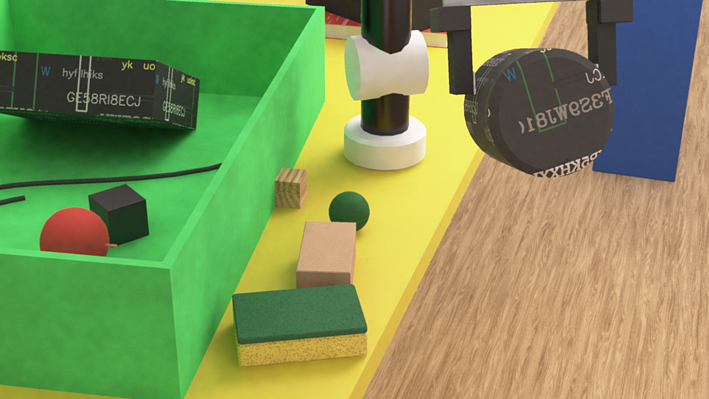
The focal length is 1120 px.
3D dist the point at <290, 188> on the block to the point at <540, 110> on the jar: 40 cm
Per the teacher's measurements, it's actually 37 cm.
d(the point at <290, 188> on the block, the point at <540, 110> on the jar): 37 cm
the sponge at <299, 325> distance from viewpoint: 82 cm
